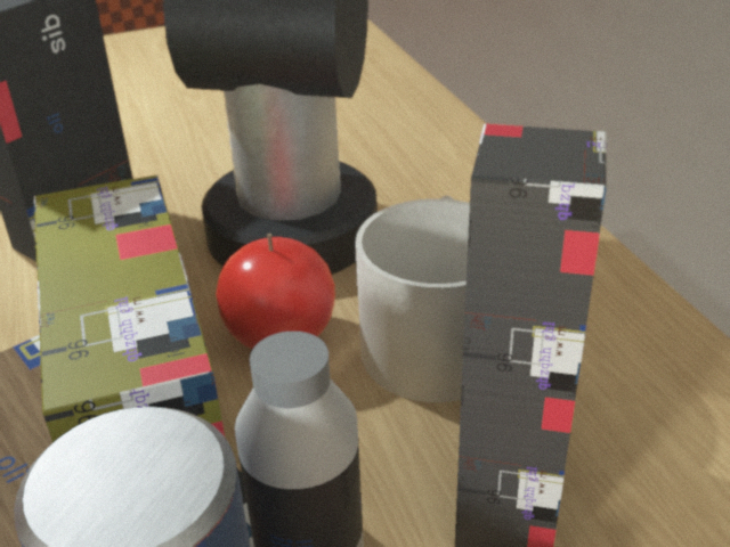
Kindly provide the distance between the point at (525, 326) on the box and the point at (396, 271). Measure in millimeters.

around 208 mm

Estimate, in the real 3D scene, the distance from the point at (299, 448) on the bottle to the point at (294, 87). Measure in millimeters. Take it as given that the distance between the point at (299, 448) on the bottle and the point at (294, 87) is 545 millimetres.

545 mm

